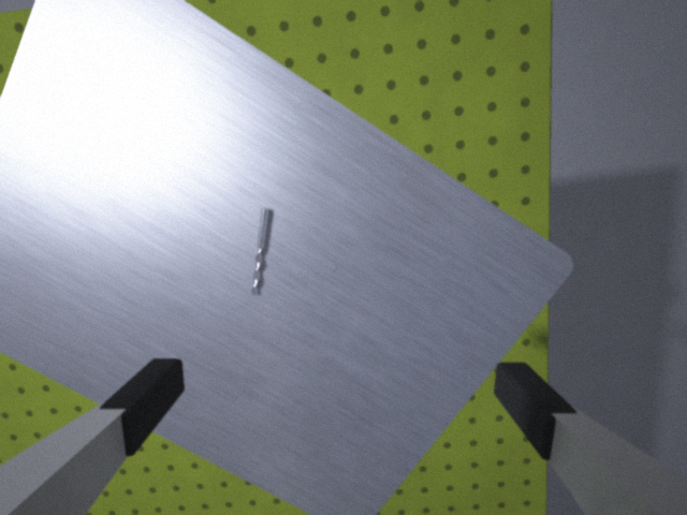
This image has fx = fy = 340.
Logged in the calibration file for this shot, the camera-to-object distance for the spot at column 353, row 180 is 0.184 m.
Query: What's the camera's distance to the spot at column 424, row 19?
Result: 0.167 m
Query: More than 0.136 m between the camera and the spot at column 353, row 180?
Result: yes
